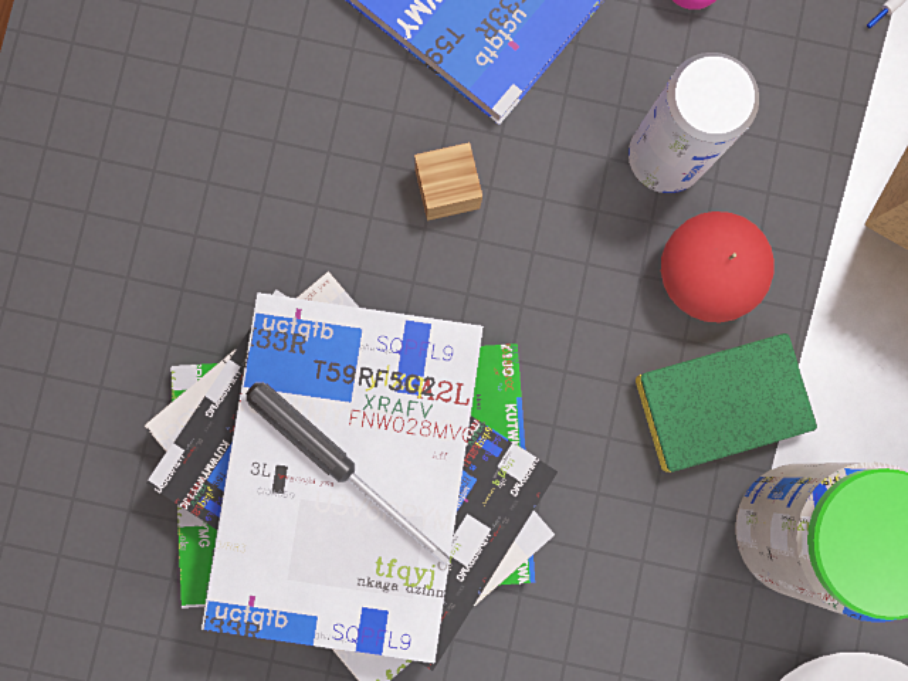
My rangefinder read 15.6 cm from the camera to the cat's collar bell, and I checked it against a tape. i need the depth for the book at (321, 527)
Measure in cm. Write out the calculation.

True size ≈ 13.5 cm
Endpoints: (230, 461), (458, 494)
Size in the image = √((458 - 230)² + (494 - 461)²) = 230 px
Focal length ≈ 1190 px
Distance = focal length · true size / size in the image = 1190 · 13.5 / 230 = 69.8 cm
